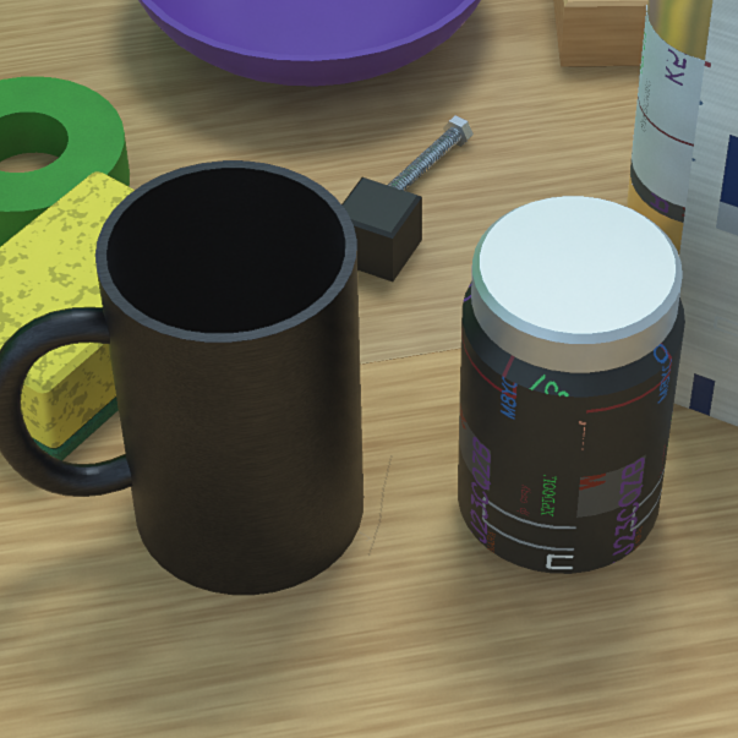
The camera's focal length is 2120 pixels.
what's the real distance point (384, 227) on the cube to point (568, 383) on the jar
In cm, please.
15.3 centimeters.
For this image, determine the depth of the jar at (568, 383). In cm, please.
57.1 centimeters.
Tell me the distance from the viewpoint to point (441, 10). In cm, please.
80.6 centimeters.
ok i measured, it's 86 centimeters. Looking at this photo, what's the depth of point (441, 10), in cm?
86 centimeters.
